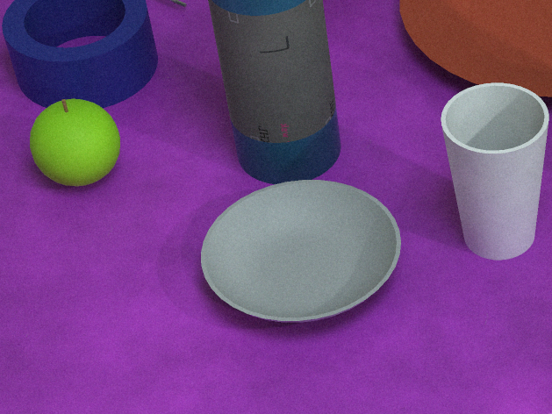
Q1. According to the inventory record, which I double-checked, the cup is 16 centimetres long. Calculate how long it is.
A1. 16 centimetres

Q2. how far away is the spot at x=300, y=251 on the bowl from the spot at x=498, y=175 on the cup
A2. 21.9 centimetres

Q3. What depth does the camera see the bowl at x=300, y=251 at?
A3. 160.6 centimetres

